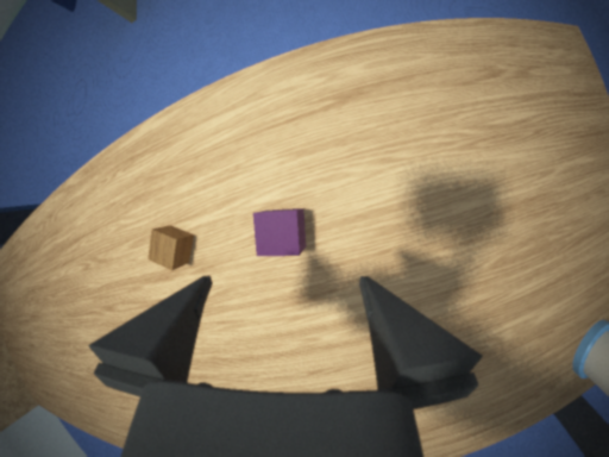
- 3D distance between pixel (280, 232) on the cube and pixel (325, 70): 6 inches
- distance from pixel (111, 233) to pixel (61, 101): 76.9 inches
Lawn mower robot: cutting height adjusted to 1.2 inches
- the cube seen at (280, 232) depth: 8 inches
